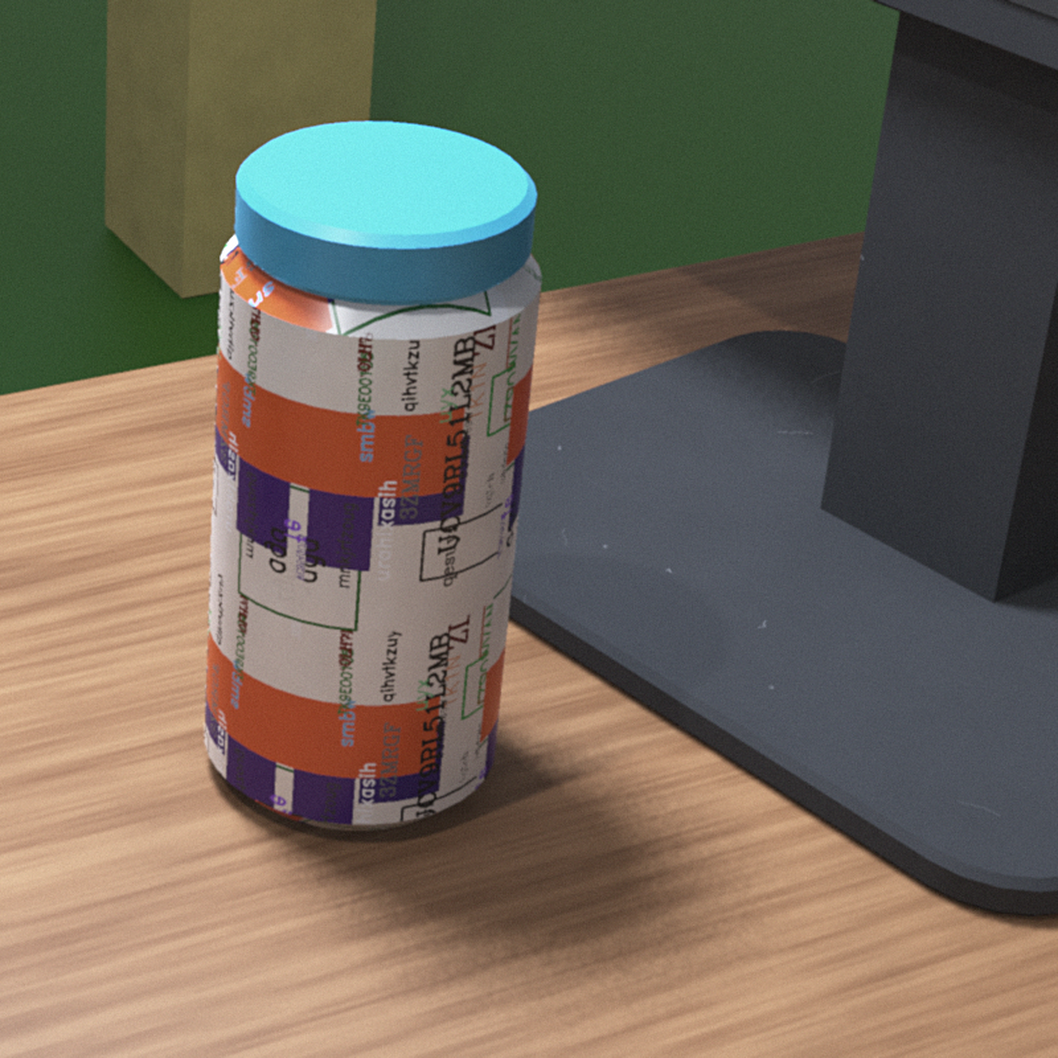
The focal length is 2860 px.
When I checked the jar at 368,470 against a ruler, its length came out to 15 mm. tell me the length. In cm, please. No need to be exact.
About 15 centimetres, going by the photo. Is 15 mm a typo?
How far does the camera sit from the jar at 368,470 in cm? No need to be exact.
56 centimetres
